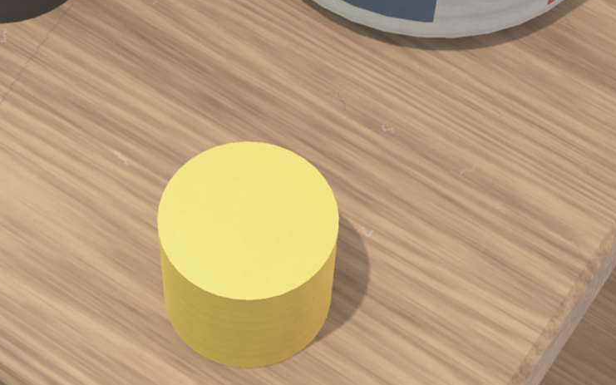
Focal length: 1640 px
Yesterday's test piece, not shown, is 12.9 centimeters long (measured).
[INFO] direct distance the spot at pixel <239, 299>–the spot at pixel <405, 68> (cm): 7.3
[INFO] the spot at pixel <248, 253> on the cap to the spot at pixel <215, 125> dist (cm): 4.8
